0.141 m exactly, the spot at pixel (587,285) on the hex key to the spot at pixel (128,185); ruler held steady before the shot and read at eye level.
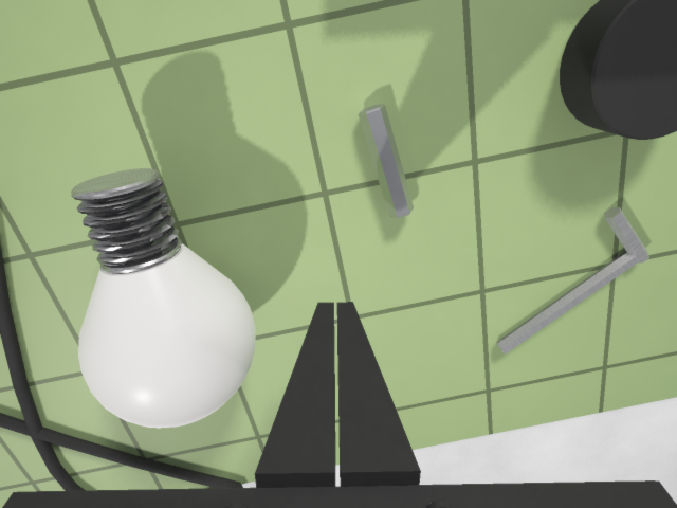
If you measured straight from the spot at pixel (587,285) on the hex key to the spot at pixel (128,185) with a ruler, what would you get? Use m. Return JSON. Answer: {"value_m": 0.141}
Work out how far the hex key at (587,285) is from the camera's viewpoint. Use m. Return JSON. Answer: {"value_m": 0.147}
